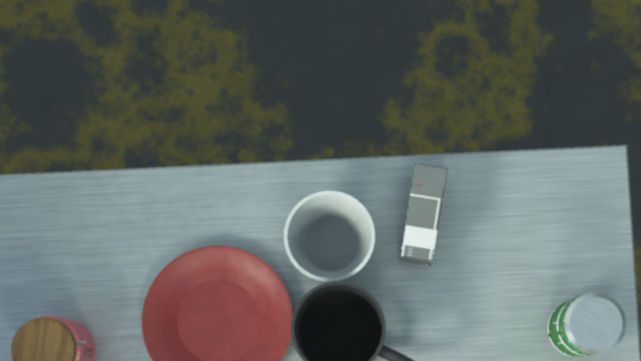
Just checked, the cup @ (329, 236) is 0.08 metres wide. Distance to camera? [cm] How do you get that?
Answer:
True size ≈ 8.0 cm, as given
Endpoints: (284, 236), (374, 236)
Apparent size = 374 − 284 = 90 px
Focal length ≈ 1580 px
Depth = focal length × true size ÷ apparent size = 1580 × 8.0 ÷ 90 = 140.4 cm
